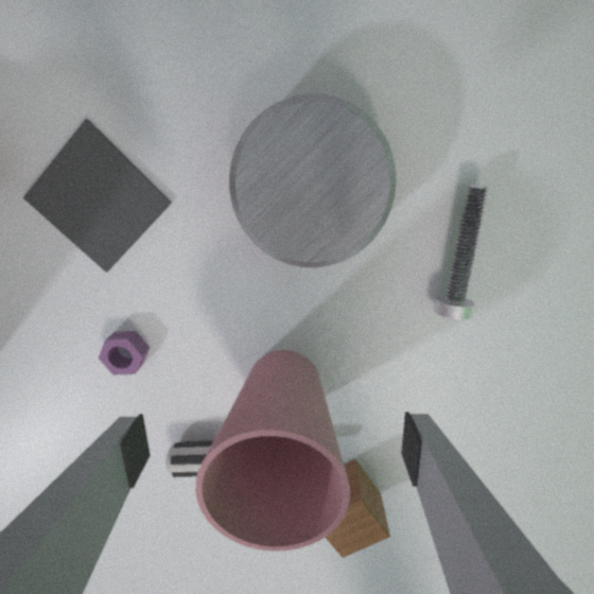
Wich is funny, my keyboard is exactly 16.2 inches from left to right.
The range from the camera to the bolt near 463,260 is 8.7 inches.
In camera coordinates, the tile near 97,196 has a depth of 8.9 inches.
